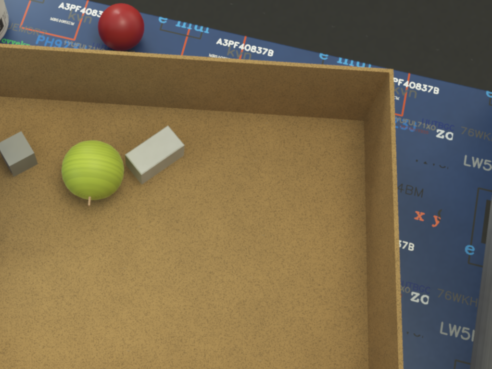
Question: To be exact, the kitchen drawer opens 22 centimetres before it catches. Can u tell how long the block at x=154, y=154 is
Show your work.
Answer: Depth ≈ 96.0 cm
Edges: (131, 171), (178, 138)
Size in pixels = √((178 - 131)² + (171 - 138)²) = 57 px
Focal length ≈ 840 px
Physical size = depth × size in pixels / focal length = 96.0 × 57 / 840 = 6.5 cm
